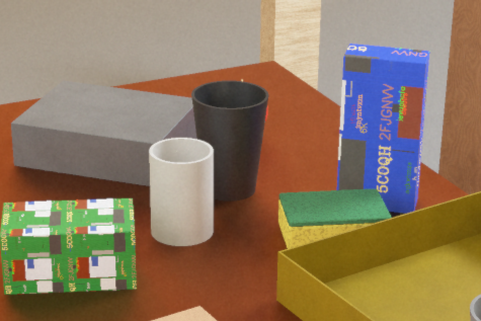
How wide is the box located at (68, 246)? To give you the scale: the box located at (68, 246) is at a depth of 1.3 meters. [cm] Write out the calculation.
Depth = 130.0 cm (as stated)
Opposite edges: (1, 248), (134, 243)
Size in pixels = √((134 - 1)² + (248 - 243)²) = 133 px
Focal length ≈ 1320 px
Real size = depth · size in pixels / focal length = 130.0 · 133 / 1320 = 13.1 cm
